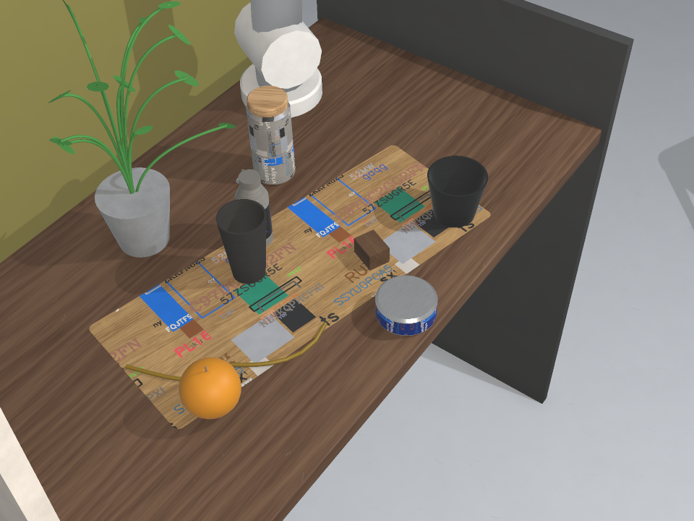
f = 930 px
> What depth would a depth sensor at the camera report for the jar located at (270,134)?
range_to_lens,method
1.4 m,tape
1.4 m
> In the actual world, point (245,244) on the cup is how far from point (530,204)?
0.46 m
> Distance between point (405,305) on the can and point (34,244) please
0.58 m
